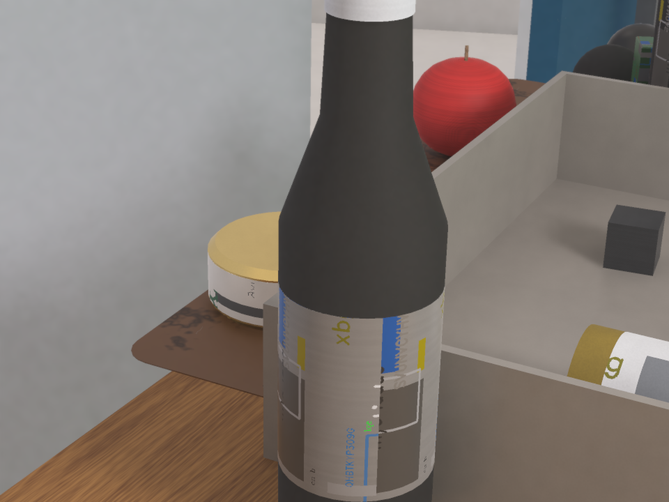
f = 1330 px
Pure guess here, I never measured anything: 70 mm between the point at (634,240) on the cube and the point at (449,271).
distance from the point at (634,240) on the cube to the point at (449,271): 106 mm
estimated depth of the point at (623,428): 488 mm
